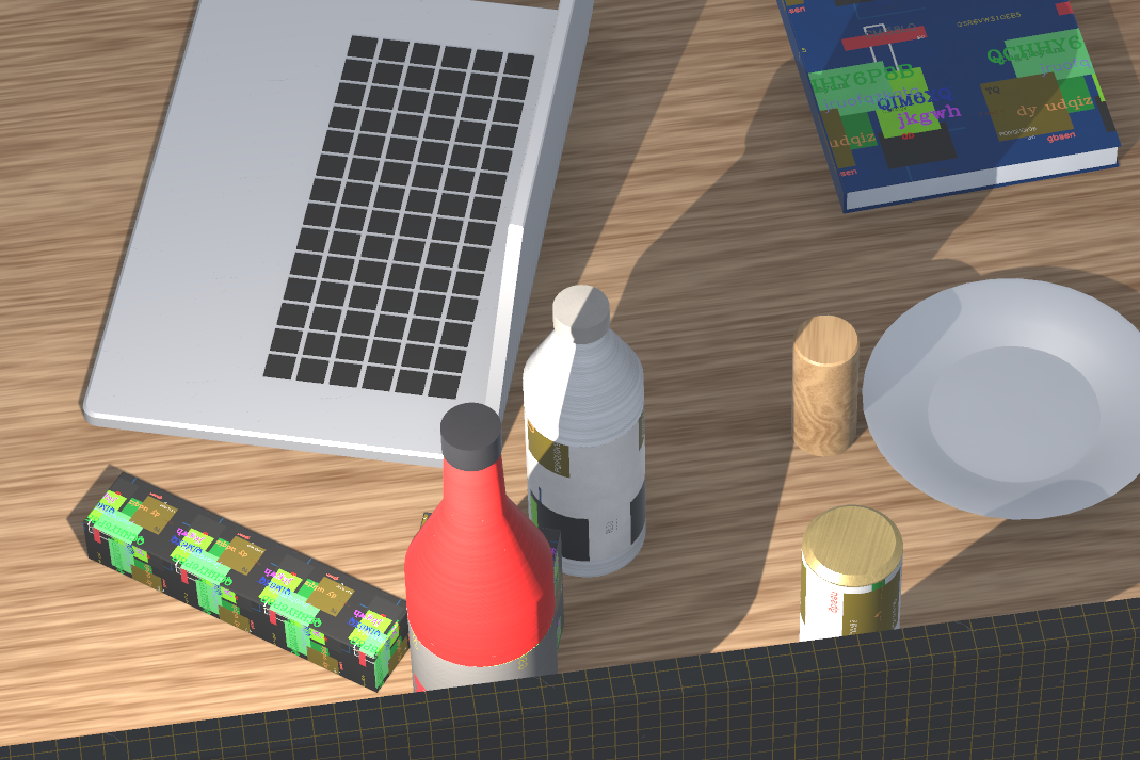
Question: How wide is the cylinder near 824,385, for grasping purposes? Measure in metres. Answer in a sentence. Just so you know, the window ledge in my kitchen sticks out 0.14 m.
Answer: I'd say 0.04 m.

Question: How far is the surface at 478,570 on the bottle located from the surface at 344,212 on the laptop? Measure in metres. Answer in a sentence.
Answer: I'd say 0.46 m.

